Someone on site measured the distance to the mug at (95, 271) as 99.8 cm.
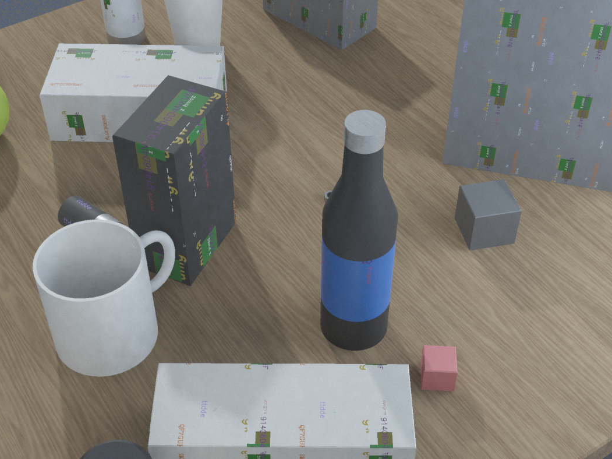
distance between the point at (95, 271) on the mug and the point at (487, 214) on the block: 41.9 cm
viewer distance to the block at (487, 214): 104.5 cm
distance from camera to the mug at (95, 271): 99.8 cm
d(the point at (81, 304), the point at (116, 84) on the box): 38.4 cm
